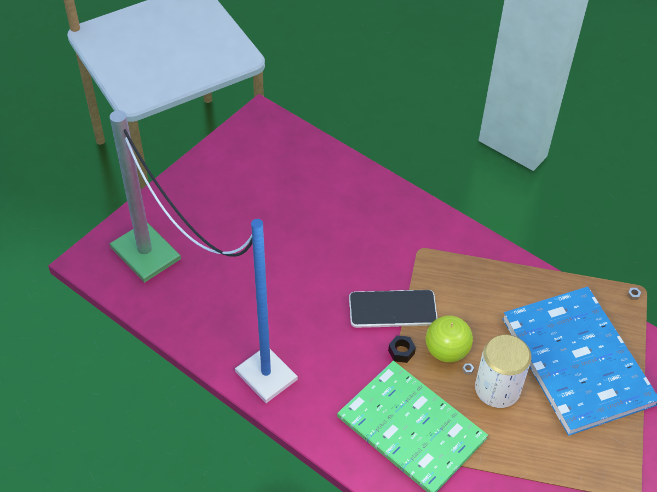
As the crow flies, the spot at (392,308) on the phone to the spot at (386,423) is 0.22m.
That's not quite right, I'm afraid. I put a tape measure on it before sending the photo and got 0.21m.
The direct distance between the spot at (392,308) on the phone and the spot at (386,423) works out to 0.21m.
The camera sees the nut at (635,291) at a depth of 1.7m.
